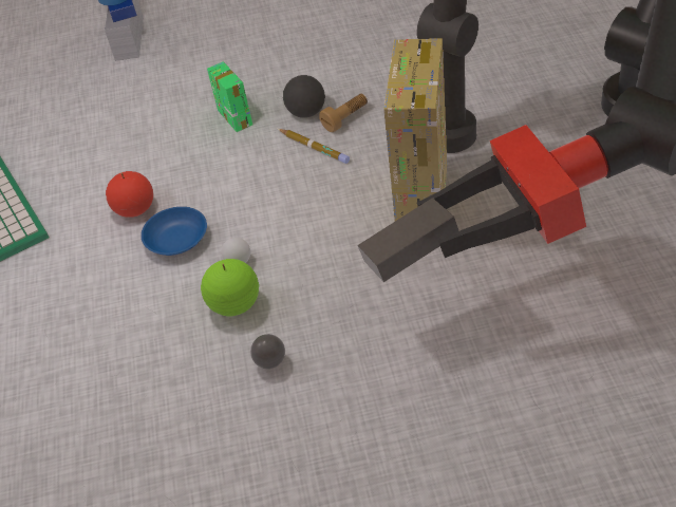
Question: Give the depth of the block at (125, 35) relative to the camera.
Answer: 63.7 inches

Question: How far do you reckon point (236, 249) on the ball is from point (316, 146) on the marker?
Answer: 10 inches

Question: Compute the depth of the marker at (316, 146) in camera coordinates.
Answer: 55.7 inches

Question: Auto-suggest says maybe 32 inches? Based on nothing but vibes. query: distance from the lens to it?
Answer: 55.7 inches

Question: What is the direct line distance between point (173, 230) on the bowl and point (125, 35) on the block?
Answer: 18.5 inches

